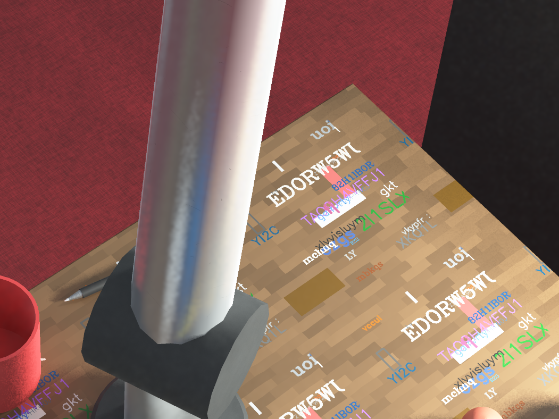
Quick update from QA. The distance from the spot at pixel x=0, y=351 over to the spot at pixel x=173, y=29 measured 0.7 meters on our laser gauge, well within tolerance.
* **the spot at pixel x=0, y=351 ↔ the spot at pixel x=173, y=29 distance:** 0.7 meters
